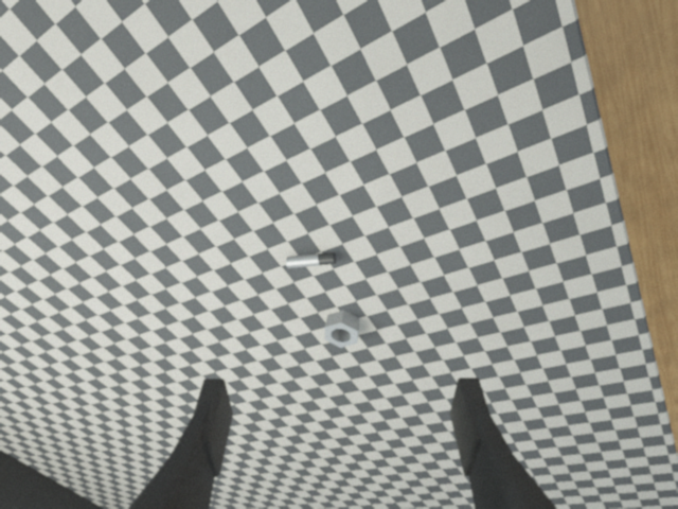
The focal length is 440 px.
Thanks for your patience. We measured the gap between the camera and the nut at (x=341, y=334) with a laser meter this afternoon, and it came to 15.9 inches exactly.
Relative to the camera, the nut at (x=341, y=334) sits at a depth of 15.9 inches.
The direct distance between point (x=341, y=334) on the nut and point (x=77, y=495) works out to 28.3 inches.
